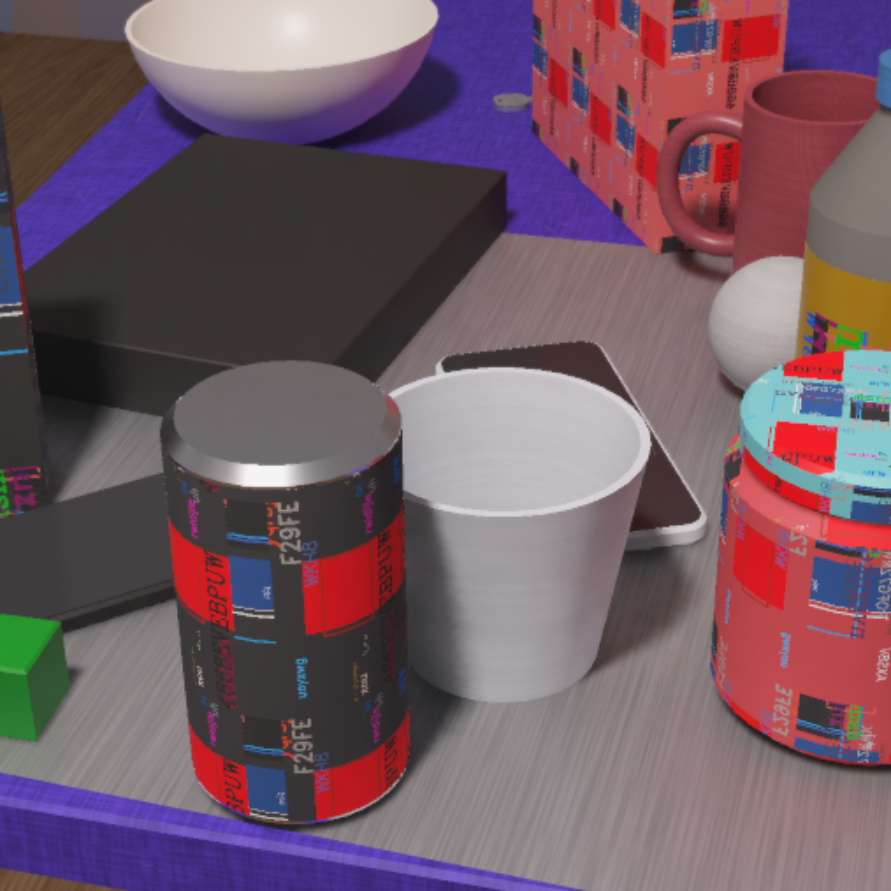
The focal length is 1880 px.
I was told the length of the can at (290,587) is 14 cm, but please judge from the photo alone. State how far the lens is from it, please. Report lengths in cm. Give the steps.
True size ≈ 13.3 cm
Endpoints: (279, 361), (292, 824)
Apparent size = √((292 − 279)² + (824 − 361)²) = 463 px
Depth = focal length × true size / apparent size = 1880 × 13.3 / 463 = 54.0 cm
